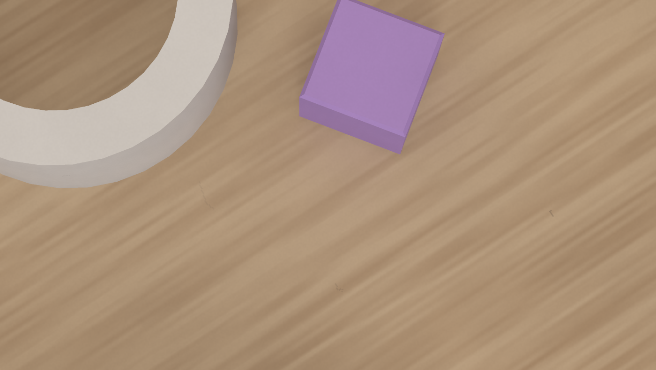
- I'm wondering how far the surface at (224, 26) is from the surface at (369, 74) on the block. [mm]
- 49 mm.
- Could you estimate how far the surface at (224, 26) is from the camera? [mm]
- 636 mm.
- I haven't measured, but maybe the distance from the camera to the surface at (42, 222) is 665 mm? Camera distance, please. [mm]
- 675 mm.
